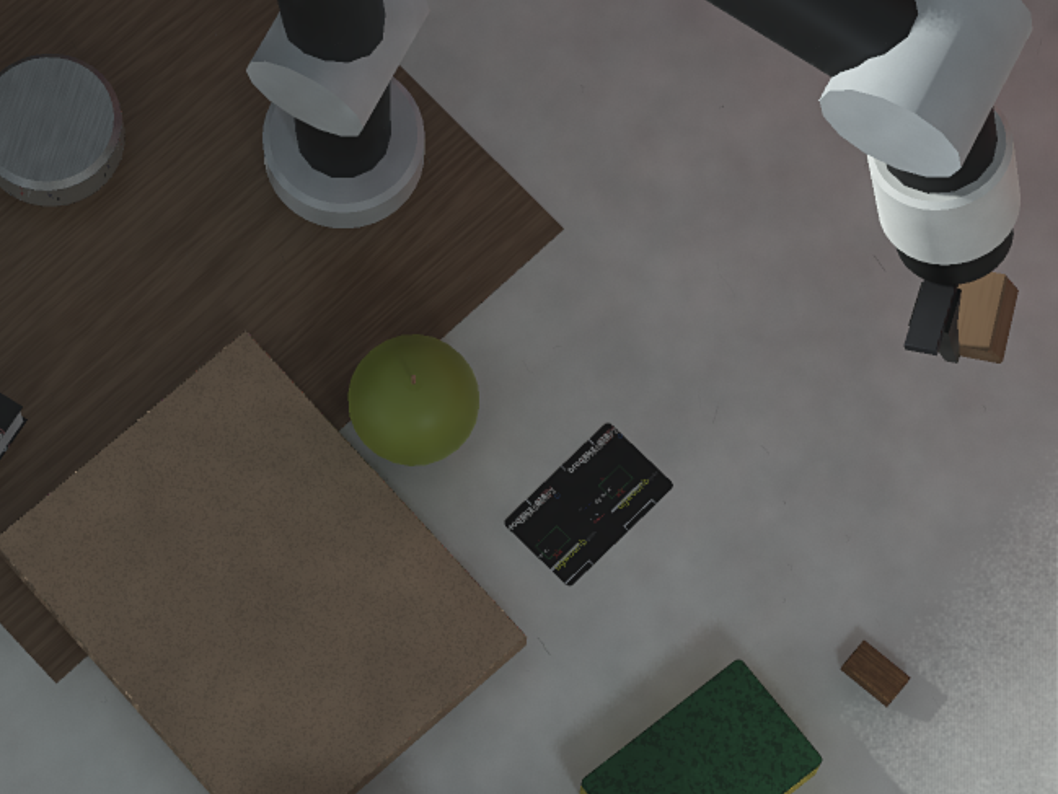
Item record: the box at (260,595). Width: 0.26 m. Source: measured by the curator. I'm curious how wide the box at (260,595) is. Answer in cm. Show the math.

Real span = 26.0 cm, as given
There's nothing to calculate: the width is 26.0 cm.
